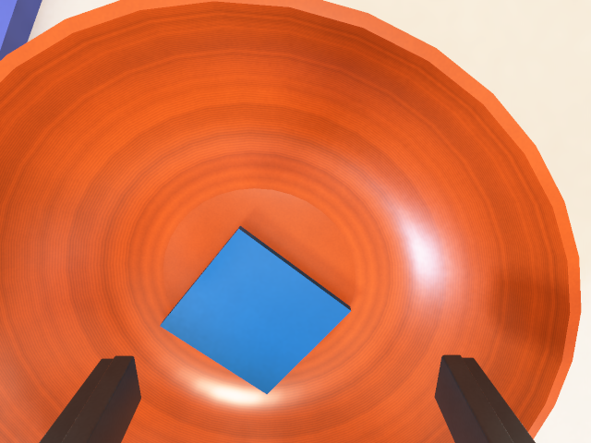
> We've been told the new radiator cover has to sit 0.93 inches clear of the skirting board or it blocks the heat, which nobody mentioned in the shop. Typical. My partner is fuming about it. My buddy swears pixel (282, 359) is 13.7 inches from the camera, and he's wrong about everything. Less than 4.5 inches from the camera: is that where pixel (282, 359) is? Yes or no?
No.
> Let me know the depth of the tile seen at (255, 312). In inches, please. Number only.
6.2
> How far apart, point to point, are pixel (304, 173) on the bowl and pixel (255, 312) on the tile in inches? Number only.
2.4
